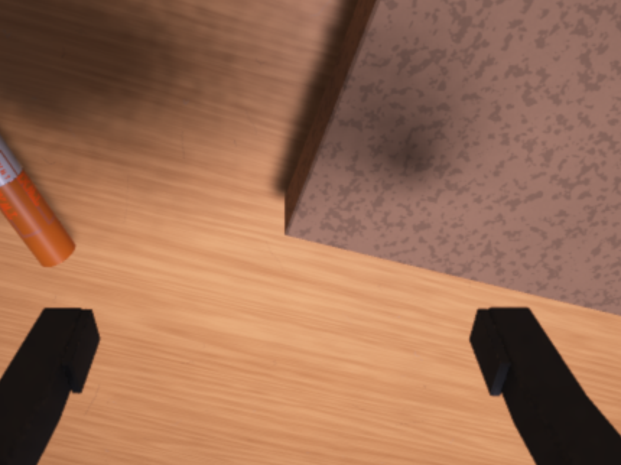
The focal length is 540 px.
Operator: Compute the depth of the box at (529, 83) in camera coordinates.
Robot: 5.8 inches, roughly.
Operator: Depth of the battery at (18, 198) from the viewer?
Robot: I'd estimate 6.8 inches.
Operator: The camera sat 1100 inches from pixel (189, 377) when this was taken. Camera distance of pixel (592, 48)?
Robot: That's 5.6 inches.
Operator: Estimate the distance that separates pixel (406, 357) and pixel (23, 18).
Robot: roughly 7.9 inches
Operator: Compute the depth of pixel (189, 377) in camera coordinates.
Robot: 1100 inches can't be right. It looks like about 10.1 inches.
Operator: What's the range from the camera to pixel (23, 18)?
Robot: Around 5.9 inches.
